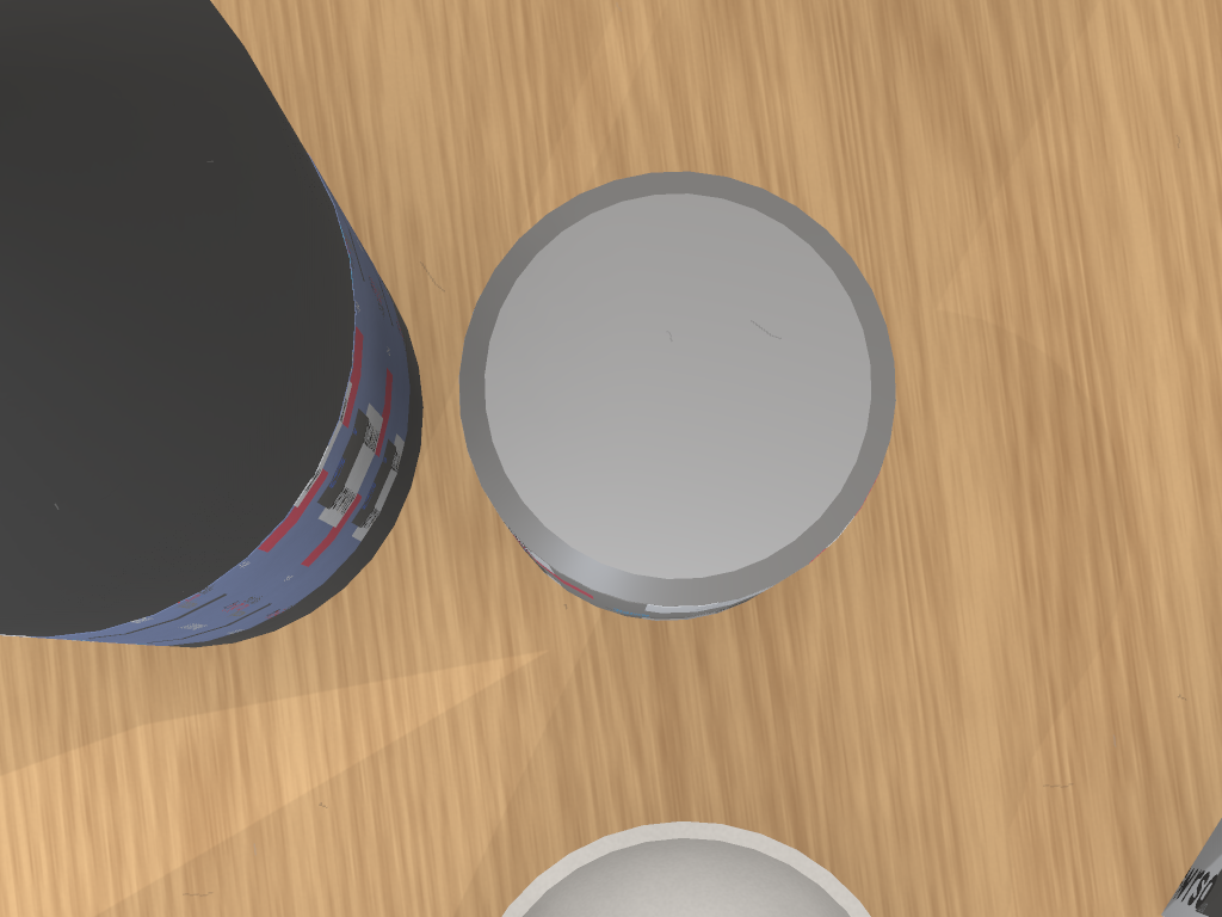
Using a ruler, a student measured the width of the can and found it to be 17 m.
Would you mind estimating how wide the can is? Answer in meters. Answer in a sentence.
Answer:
I think there's been a mix-up: it looks like 0.07 m, not 17 m.
